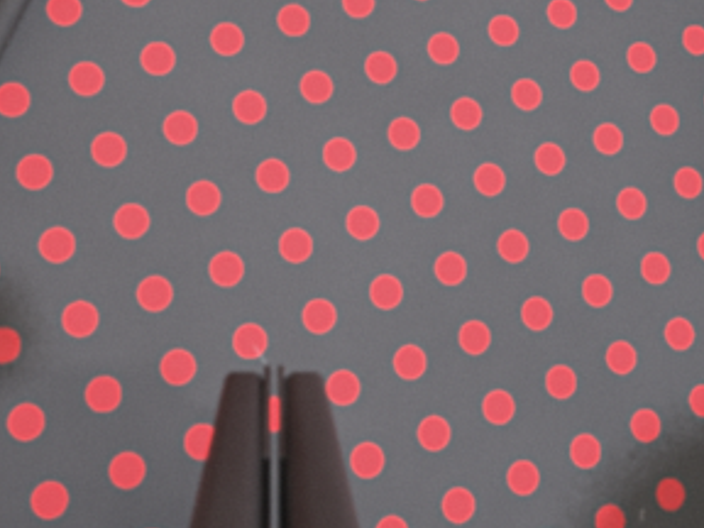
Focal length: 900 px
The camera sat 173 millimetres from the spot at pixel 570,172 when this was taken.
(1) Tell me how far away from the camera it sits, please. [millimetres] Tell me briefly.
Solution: From what you told me, 173 millimetres.
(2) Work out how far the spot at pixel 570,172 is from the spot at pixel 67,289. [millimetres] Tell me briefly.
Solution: It comes to 94 millimetres.
